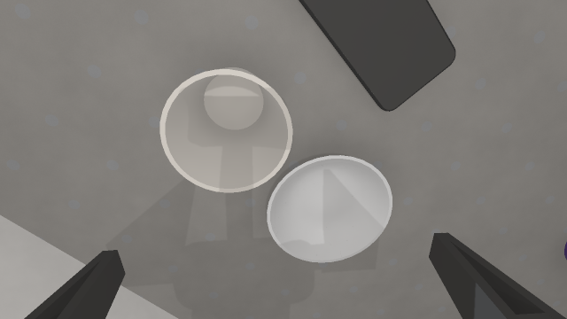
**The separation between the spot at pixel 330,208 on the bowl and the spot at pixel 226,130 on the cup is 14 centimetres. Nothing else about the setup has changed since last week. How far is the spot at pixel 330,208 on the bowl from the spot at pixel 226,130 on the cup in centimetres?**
14 centimetres

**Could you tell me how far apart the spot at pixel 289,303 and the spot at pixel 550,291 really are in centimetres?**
36.8 centimetres

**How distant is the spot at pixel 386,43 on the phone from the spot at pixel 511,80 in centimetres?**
13.8 centimetres

